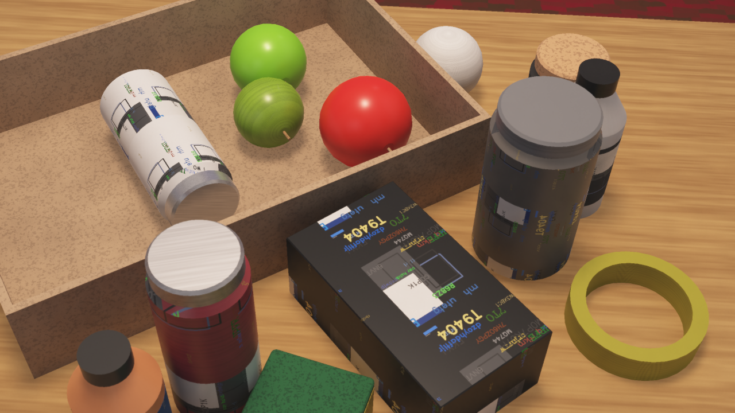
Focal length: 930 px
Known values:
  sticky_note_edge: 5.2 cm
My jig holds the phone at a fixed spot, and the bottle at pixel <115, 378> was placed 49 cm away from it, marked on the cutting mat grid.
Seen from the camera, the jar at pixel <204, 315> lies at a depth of 49.3 cm.
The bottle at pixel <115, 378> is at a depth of 49 cm.
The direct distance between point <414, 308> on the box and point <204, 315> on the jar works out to 14.2 cm.
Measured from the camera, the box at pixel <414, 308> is 57.6 cm away.
